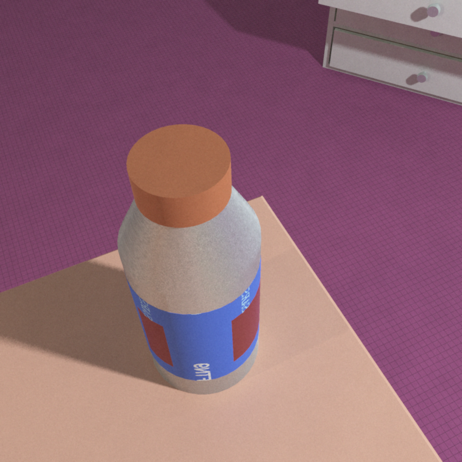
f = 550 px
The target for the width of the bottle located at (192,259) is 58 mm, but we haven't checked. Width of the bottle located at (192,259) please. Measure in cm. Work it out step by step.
Depth: about 18.1 cm
Endpoints: (120, 258), (260, 260)
Size in pixels = sqrt((260 - 120)^2 + (260 - 258)^2) = 140 px
Physical size = depth * size in pixels / focal length = 18.1 * 140 / 550 = 4.6 cm
